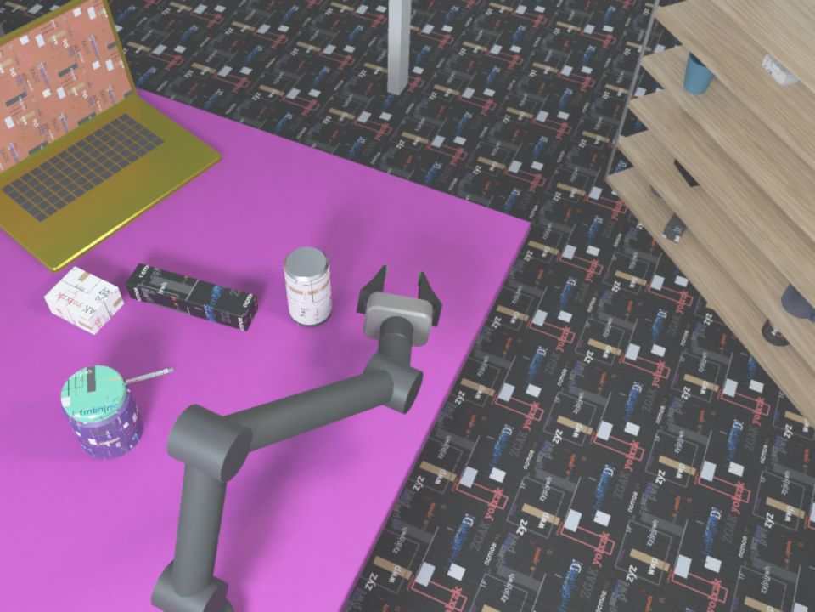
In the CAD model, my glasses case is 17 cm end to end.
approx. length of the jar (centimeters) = 13
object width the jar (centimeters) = 8.4
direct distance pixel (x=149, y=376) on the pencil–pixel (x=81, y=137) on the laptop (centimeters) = 53.9
